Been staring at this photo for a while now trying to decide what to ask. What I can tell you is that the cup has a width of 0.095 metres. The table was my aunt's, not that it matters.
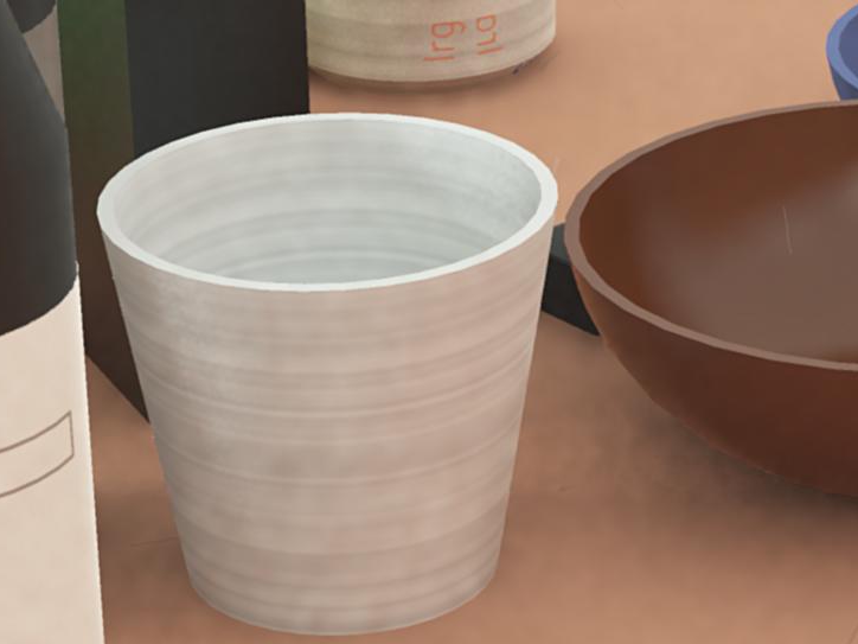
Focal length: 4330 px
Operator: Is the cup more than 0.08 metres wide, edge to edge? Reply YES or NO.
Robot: YES.
